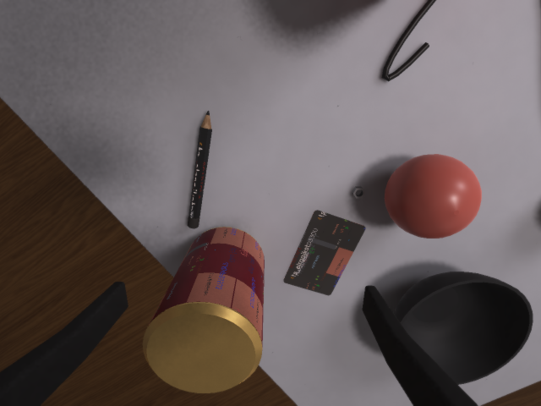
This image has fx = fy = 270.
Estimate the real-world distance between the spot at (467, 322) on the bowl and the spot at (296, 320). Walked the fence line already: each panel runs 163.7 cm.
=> About 18.5 cm apart.
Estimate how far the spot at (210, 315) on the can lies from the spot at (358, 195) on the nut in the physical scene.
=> 16.2 cm or so.
